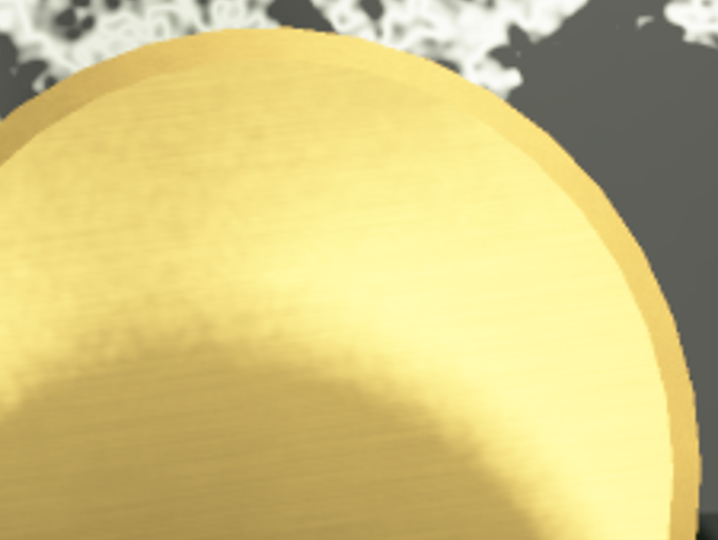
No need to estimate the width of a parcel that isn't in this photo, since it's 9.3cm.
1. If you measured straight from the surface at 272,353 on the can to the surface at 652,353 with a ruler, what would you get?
~3.2cm.
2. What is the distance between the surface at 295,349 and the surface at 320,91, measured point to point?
~2.2cm.
